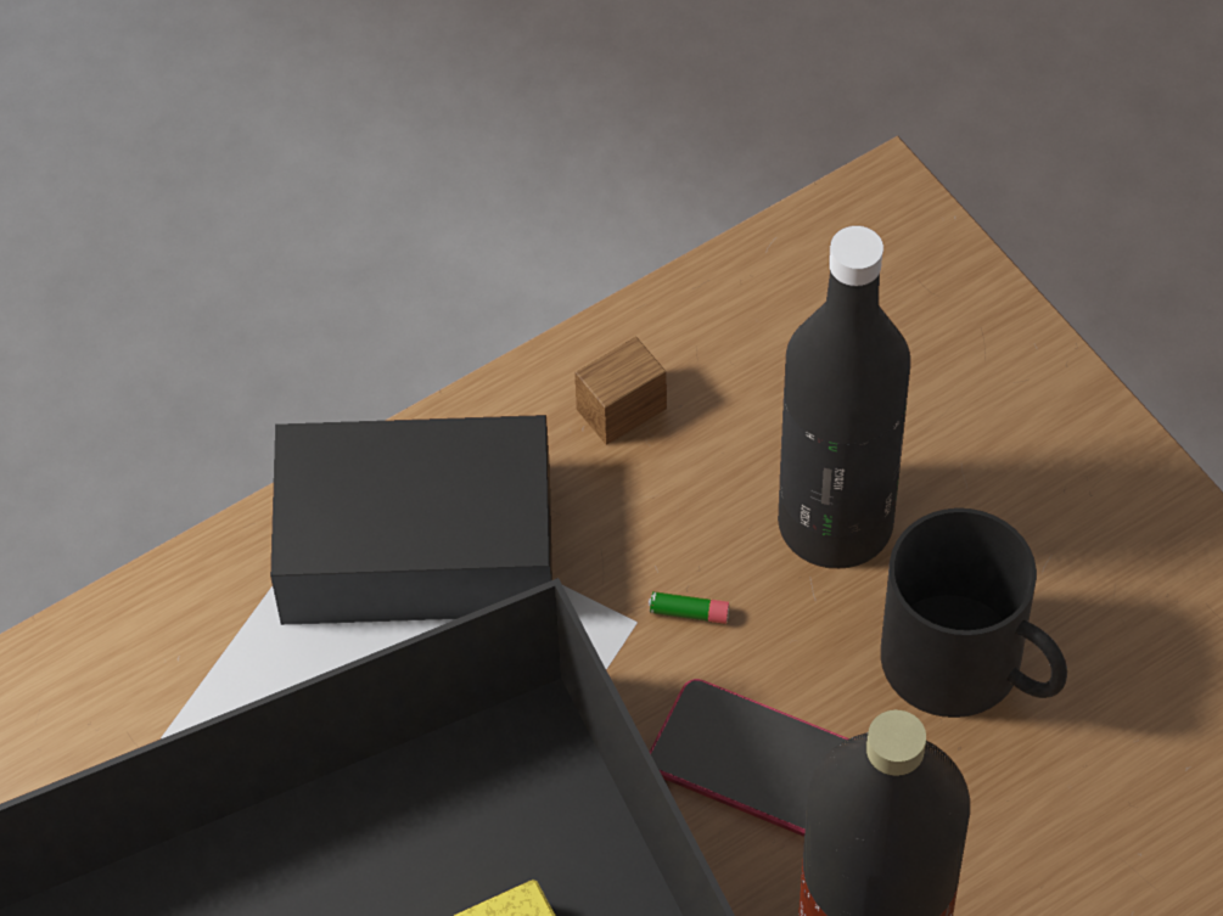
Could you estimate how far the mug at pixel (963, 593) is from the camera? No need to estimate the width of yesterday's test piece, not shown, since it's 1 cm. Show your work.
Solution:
Actual span ~ 9.8 cm
Endpoints: (882, 630), (1033, 594)
Span in the image = sqrt((1033 - 882)**2 + (630 - 594)**2) = 155 px
Focal length ~ 3240 px
Depth = focal length * actual span / span in the image = 3240 * 9.8 / 155 = 204.9 cm
